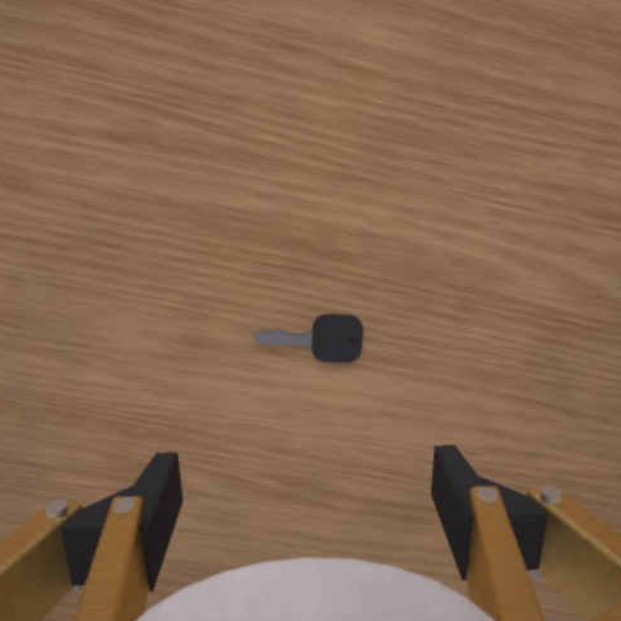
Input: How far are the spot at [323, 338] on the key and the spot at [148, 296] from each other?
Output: around 9.3 centimeters
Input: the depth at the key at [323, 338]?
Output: around 25.8 centimeters
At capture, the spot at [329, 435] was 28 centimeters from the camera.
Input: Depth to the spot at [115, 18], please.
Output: around 20.4 centimeters
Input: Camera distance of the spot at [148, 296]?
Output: around 24.9 centimeters
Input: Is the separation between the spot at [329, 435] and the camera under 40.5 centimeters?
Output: yes
